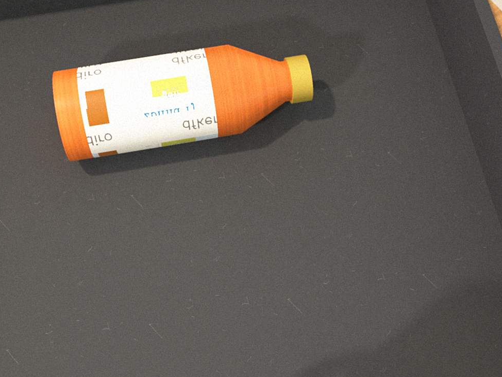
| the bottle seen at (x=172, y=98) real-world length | 160 millimetres. |
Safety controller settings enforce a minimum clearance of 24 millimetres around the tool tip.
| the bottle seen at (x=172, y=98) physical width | 56 millimetres. |
